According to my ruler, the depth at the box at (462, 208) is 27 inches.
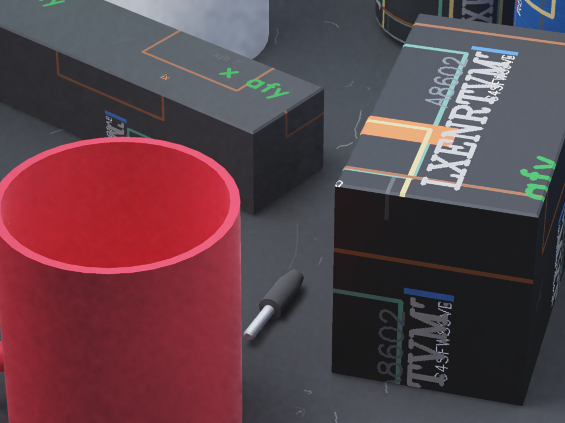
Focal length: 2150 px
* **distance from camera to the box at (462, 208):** 27 inches
